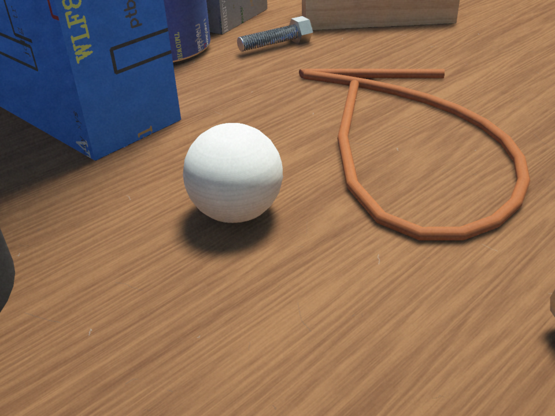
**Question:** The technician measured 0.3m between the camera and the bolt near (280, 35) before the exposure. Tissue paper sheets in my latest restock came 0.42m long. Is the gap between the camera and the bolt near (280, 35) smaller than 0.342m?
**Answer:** yes

